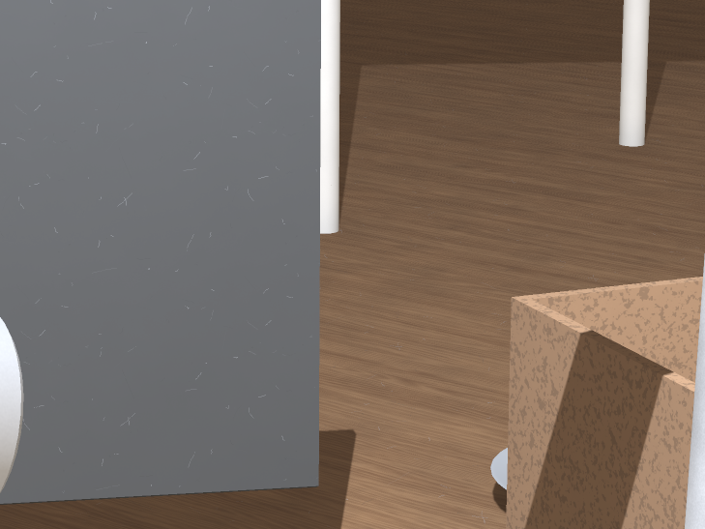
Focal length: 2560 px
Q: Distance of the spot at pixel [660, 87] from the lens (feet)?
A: About 10.3 ft.
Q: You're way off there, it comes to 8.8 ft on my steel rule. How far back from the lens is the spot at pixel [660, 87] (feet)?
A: 8.8 ft.
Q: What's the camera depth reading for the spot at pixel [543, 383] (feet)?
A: About 3.6 ft.
